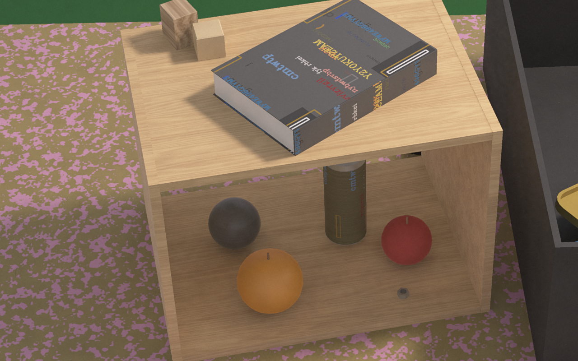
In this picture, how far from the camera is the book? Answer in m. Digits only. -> 1.66
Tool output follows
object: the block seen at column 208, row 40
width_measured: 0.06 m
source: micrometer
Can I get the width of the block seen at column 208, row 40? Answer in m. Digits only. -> 0.06
